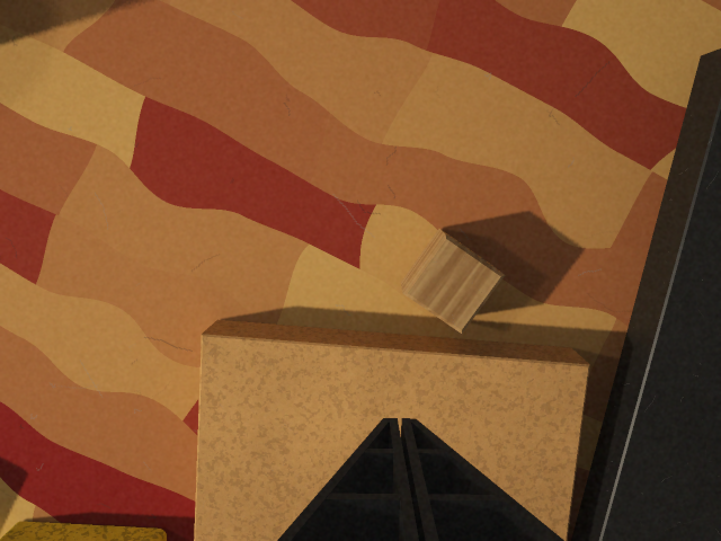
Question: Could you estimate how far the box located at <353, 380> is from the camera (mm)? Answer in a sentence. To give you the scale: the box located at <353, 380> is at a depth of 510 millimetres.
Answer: The depth of the box located at <353, 380> is 510 millimetres.

